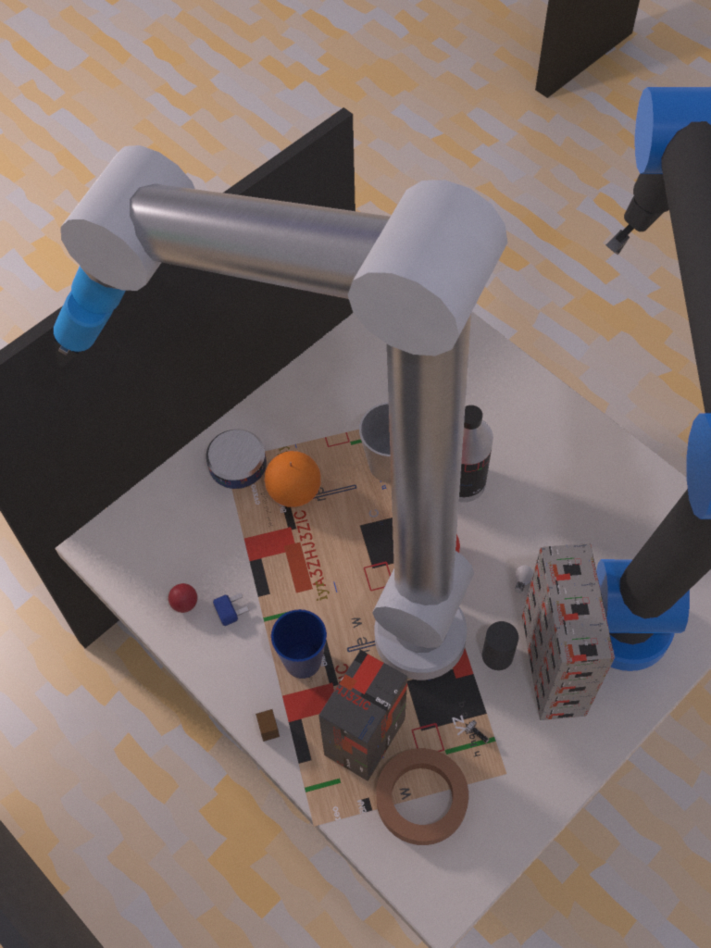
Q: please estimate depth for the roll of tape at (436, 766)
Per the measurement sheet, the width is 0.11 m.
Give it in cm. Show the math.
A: True size ≈ 11.0 cm (from the question)
Opposite edges: (376, 796), (467, 796)
Size in pixels = 467 - 376 = 91 px
Focal length ≈ 1180 px
Distance = focal length · true size / size in pixels = 1180 · 11.0 / 91 = 142.6 cm
